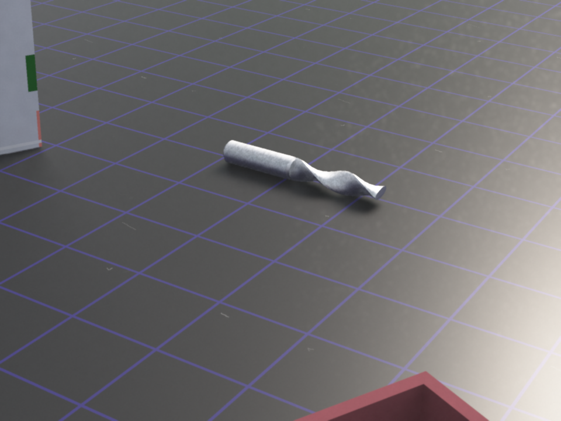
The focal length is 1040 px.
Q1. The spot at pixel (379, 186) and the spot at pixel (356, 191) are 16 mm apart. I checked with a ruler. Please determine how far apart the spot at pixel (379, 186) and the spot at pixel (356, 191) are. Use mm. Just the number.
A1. 16

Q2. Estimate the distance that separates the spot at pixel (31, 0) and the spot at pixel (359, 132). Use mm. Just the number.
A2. 477

